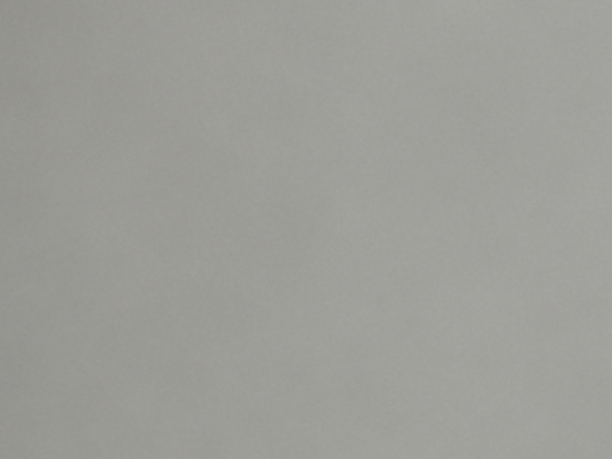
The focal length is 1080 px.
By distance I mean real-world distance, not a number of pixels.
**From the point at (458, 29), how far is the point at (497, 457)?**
roughly 11 cm

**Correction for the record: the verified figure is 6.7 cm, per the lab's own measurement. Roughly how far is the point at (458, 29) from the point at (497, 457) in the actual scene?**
6.7 cm

